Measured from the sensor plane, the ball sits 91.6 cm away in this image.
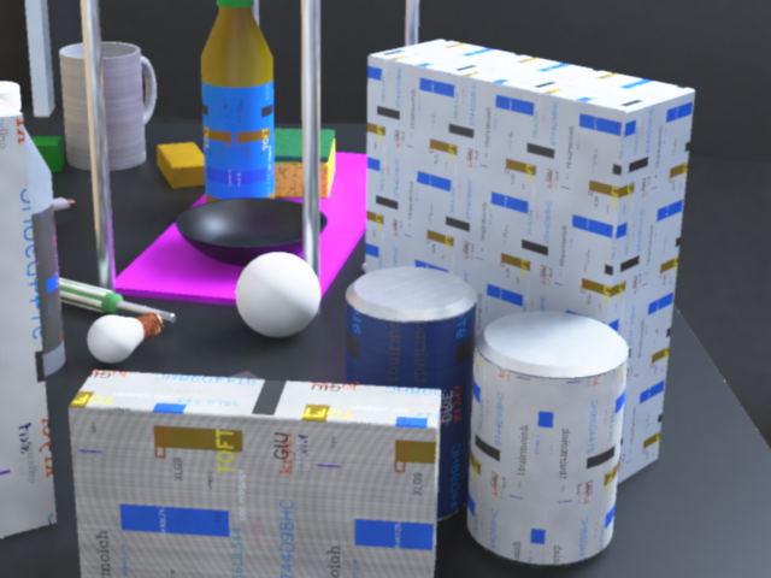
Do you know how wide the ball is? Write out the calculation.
Distance = 91.6 cm (from the question)
Opposite edges: (236, 295), (319, 295)
Size in pixels = 319 - 236 = 83 px
Focal length ≈ 1390 px
Real size = distance * size in pixels / focal length = 91.6 * 83 / 1390 = 5.5 cm
